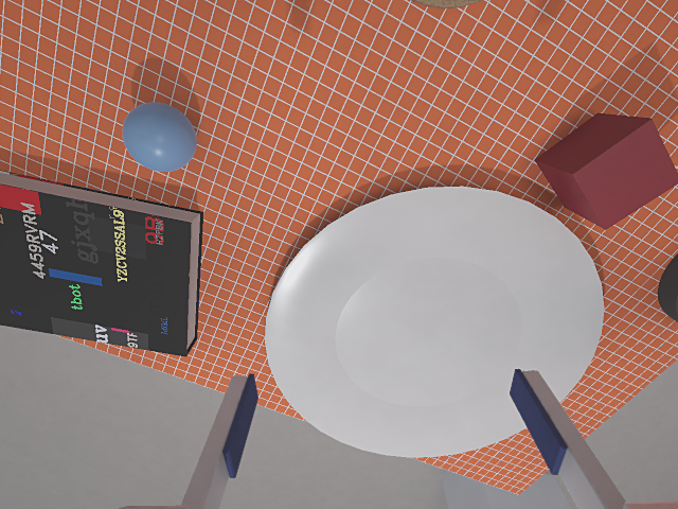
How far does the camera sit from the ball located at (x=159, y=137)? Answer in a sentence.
In camera coordinates, the ball located at (x=159, y=137) has a depth of 19.5 cm.

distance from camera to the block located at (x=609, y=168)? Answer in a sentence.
Measured from the camera, the block located at (x=609, y=168) is 19.1 cm away.

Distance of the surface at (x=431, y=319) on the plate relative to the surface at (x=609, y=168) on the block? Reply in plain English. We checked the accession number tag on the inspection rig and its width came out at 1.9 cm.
Straight-line distance, the surface at (x=609, y=168) on the block to the surface at (x=431, y=319) on the plate: 15.6 cm.

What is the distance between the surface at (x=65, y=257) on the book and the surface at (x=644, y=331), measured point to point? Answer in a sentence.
Going straight from the surface at (x=65, y=257) on the book to the surface at (x=644, y=331) covers 45.3 cm.

